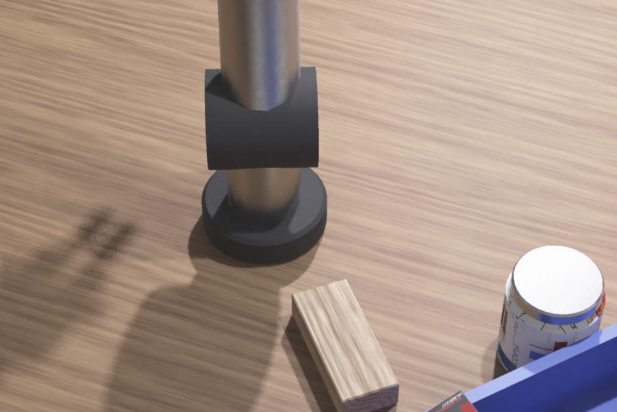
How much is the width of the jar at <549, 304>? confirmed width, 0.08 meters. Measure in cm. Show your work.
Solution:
True span ≈ 8.0 cm (as stated)
Answer: 8.0 cm
